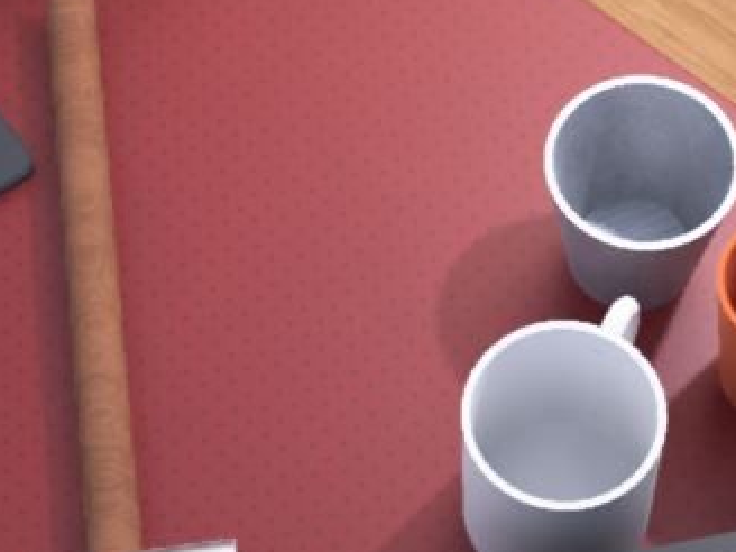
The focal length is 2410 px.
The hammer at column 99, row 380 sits 113.9 cm from the camera.
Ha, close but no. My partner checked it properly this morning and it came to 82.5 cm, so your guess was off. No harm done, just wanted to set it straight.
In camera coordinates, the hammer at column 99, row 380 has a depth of 82.5 cm.
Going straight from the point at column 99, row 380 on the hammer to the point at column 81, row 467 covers 3.1 cm.
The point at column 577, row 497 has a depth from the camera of 81.6 cm.
